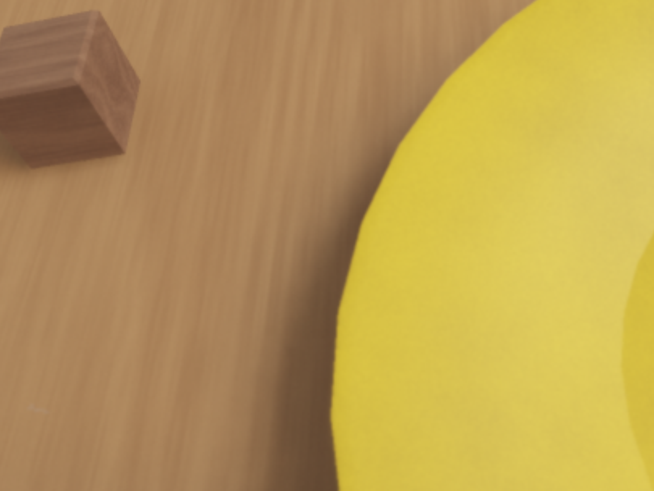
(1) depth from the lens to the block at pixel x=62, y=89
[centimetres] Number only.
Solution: 17.5
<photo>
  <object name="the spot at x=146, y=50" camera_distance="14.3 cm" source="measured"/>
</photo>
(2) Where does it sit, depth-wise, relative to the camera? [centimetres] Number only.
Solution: 14.3
